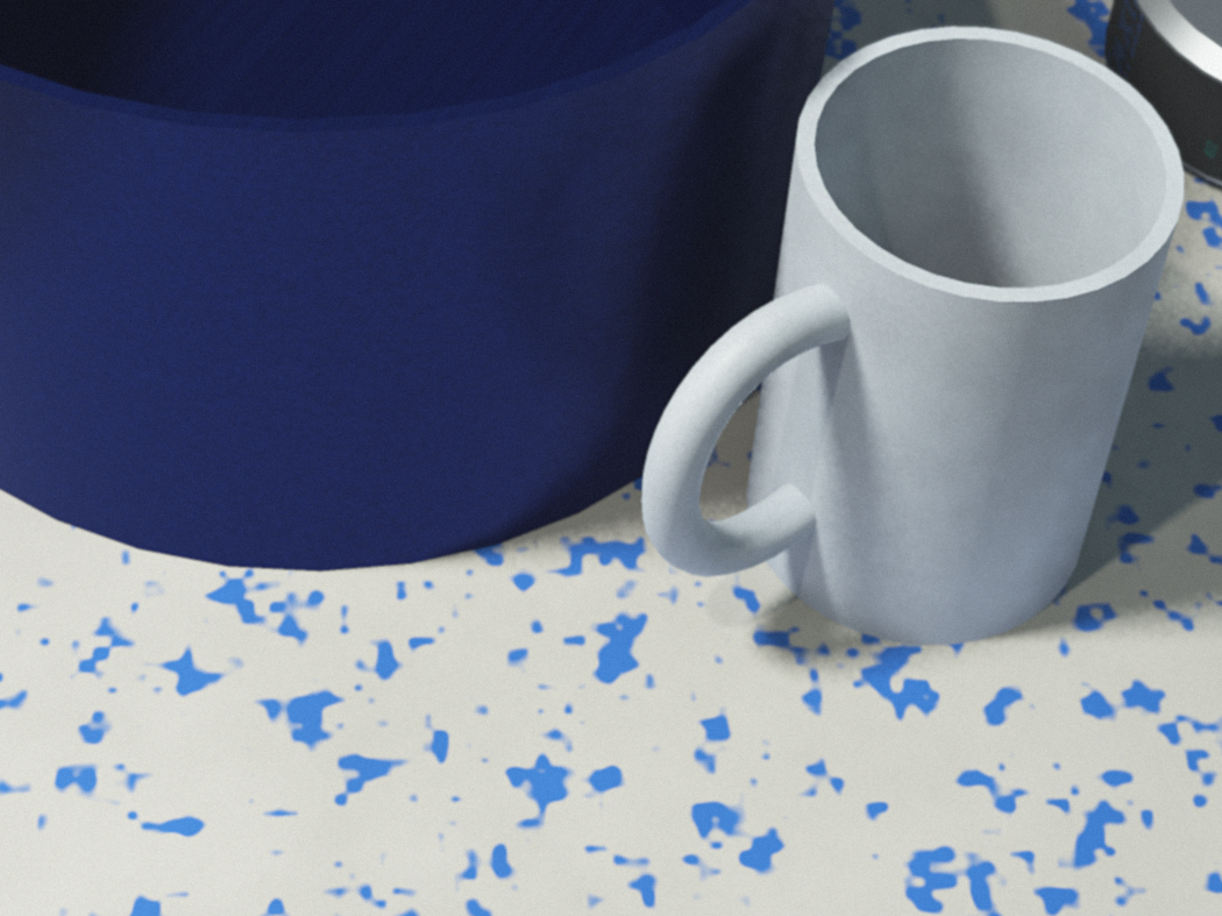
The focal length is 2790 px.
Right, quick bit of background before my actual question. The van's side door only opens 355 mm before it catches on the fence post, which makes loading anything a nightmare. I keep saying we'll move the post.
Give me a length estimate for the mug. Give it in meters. ~0.114m.
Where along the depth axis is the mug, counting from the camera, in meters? ~0.468m.
